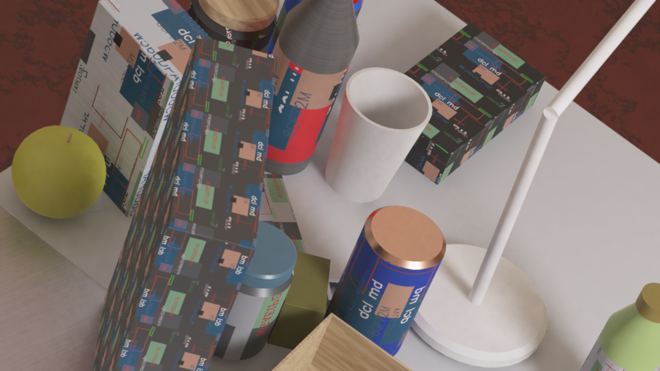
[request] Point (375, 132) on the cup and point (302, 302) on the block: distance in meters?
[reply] ~0.18 m
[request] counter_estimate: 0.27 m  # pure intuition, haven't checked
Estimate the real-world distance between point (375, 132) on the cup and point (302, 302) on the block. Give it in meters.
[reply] ~0.18 m
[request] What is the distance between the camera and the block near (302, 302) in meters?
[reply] ~2.04 m
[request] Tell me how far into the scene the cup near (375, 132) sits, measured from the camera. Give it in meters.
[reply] ~2.14 m
